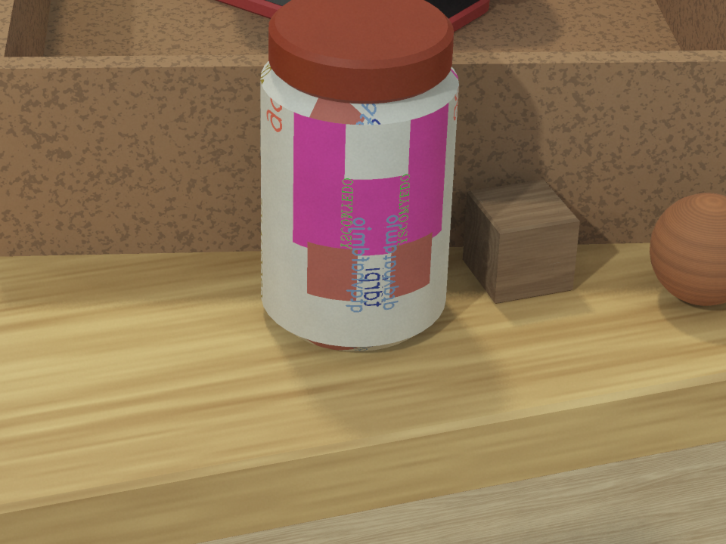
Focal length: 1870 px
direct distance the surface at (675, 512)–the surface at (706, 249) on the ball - 1.373m
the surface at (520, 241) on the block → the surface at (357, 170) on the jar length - 0.085m
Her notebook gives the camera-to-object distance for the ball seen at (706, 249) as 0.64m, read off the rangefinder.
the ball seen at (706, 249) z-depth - 0.64m
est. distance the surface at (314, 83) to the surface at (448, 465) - 0.132m
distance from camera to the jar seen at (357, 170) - 0.591m
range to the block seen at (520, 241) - 0.651m
